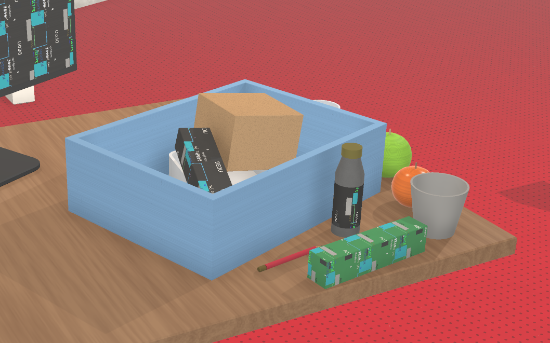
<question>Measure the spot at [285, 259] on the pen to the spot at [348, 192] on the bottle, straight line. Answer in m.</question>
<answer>0.14 meters</answer>
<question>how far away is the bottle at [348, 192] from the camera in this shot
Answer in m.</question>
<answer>1.4 meters</answer>
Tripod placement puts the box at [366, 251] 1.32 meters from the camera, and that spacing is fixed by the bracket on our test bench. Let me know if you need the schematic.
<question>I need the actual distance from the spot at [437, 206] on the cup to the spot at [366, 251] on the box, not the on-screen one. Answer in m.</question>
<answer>0.16 meters</answer>
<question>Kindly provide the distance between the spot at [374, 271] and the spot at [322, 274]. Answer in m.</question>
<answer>0.09 meters</answer>
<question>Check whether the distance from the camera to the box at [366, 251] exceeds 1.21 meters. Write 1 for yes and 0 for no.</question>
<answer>1</answer>
